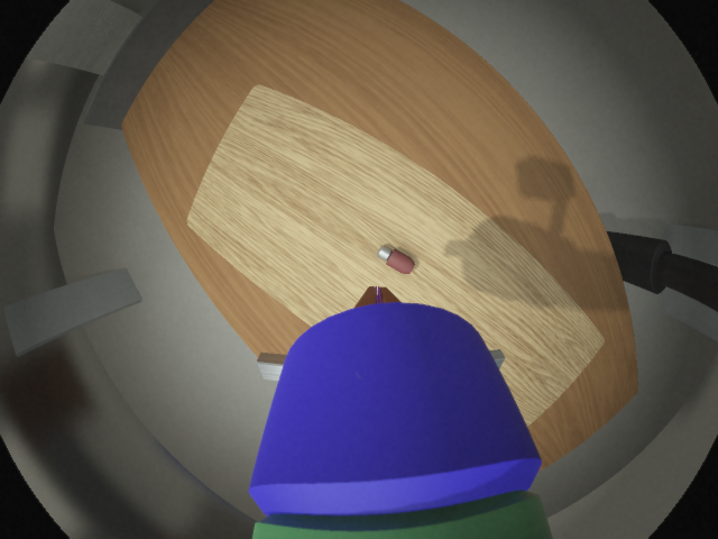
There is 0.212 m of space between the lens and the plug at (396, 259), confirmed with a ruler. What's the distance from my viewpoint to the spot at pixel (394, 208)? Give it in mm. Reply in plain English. The camera is 219 millimetres from the spot at pixel (394, 208).
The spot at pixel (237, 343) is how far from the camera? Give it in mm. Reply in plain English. Depth: 1150 millimetres.
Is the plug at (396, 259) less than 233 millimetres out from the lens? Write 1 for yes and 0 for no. 1
